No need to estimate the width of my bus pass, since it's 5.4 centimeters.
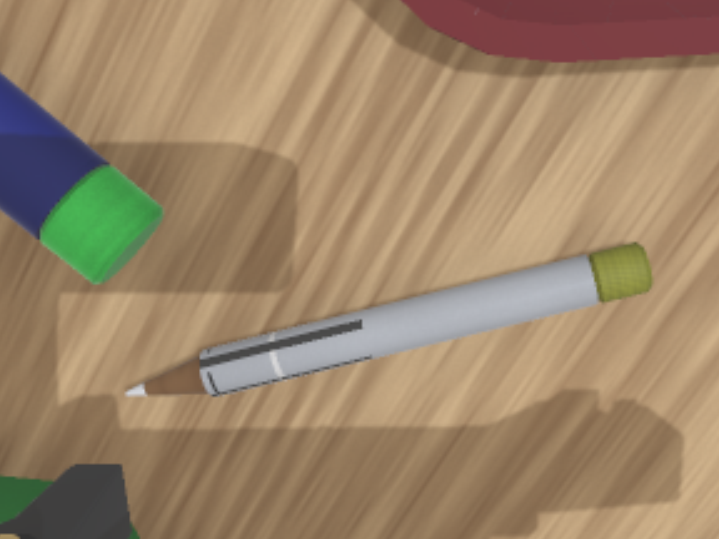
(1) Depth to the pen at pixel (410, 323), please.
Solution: 15.4 centimeters
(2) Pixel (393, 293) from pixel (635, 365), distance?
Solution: 5.1 centimeters
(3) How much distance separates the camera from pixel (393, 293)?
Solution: 16.3 centimeters
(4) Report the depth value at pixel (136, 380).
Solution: 17.4 centimeters
